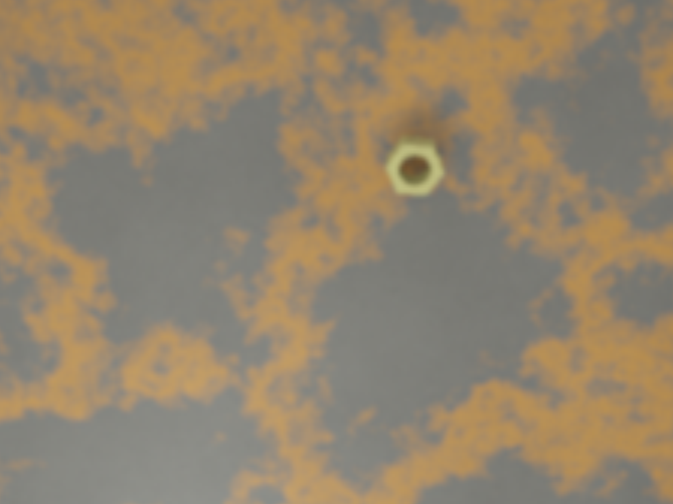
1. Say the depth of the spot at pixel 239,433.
15 inches
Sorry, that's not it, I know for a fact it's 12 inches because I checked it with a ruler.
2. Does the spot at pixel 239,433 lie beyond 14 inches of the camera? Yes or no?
no
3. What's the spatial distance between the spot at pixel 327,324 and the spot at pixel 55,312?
3 inches
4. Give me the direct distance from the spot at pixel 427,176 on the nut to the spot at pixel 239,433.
4 inches
